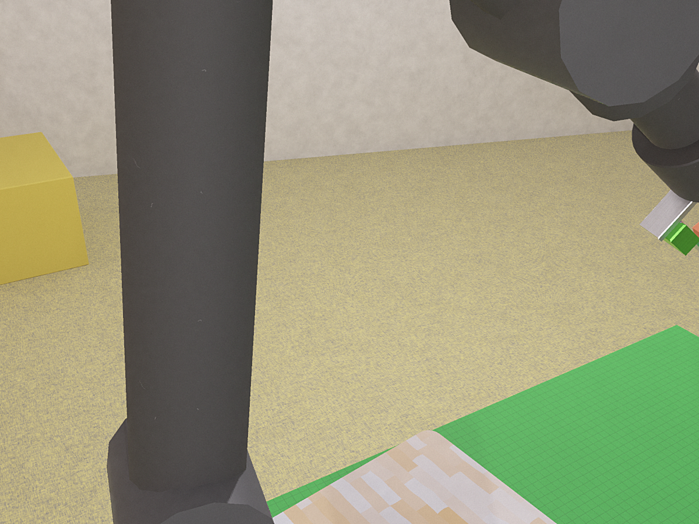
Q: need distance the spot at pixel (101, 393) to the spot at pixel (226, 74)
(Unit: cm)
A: 184 cm
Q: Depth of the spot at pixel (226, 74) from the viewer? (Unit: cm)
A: 30 cm
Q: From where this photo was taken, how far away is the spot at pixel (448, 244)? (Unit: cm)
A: 280.7 cm
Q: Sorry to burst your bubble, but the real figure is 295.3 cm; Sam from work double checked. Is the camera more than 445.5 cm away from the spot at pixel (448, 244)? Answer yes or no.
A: No
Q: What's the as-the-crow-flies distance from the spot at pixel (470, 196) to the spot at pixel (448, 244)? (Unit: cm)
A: 55 cm
